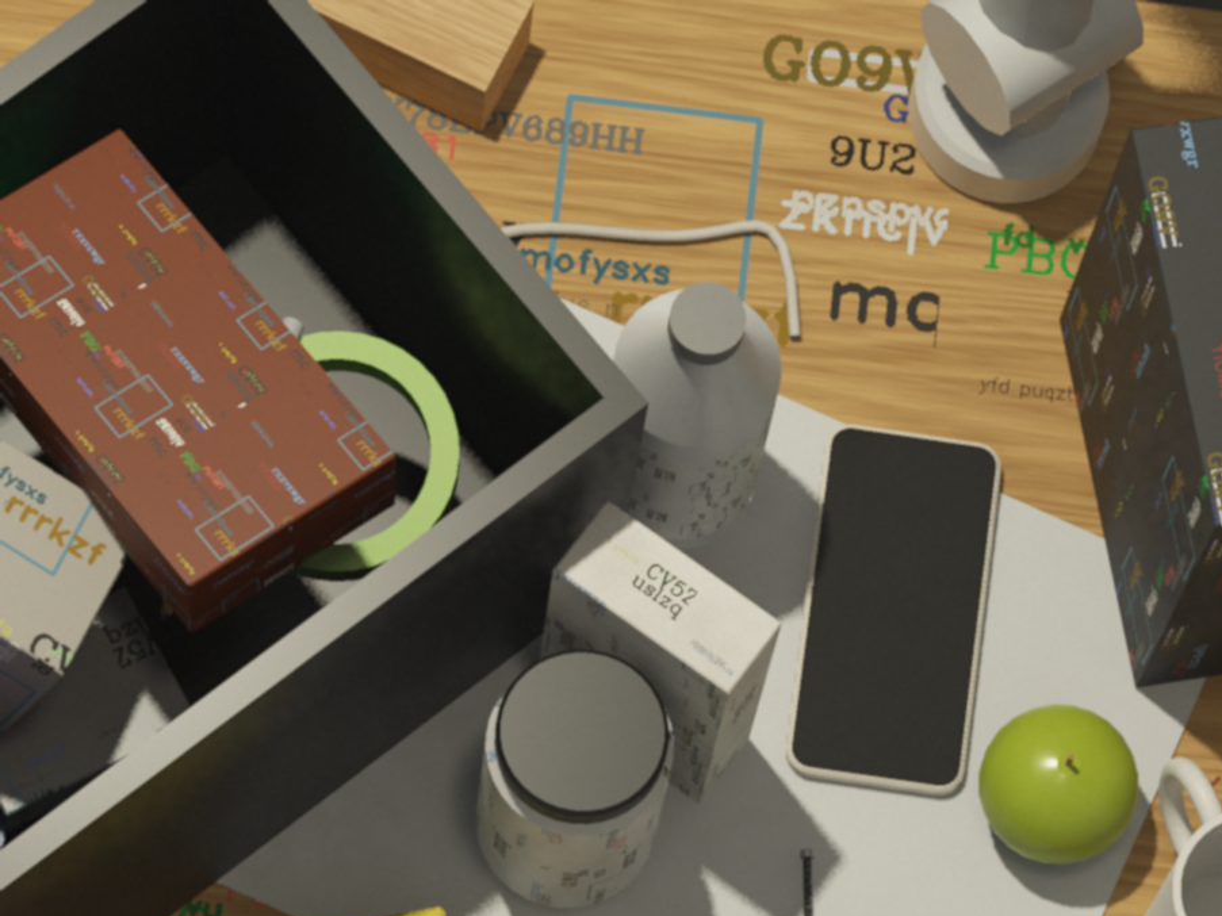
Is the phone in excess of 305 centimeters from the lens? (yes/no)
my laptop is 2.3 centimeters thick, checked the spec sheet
No.
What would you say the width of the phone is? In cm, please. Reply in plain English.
I'd put it at 7 centimeters.
